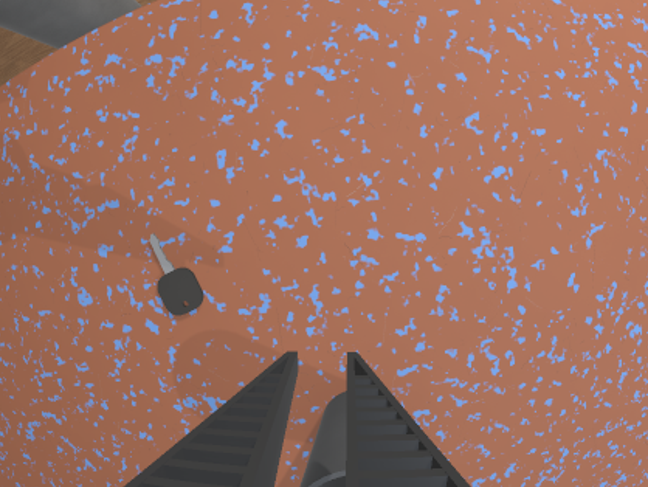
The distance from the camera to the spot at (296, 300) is 24.8 centimeters.
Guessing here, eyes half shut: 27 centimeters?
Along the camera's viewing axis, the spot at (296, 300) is 24.8 centimeters out.
